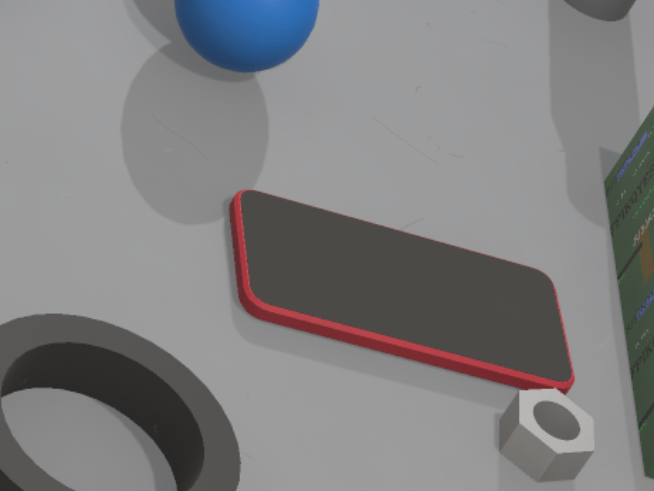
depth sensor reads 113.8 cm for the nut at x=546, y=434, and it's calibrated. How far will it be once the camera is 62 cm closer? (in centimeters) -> That comes to 51.8 cm.
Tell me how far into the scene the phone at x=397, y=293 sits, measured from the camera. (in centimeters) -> It's 117.3 cm away.
